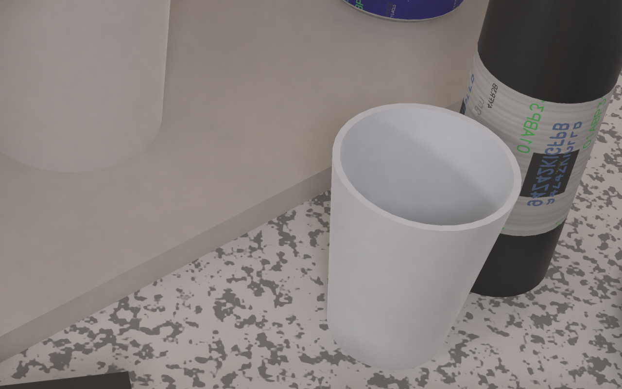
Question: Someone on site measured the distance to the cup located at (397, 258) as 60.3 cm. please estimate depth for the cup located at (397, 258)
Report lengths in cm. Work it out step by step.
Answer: Distance ≈ 60.3 cm (from the question)
So the depth is 60.3 cm.
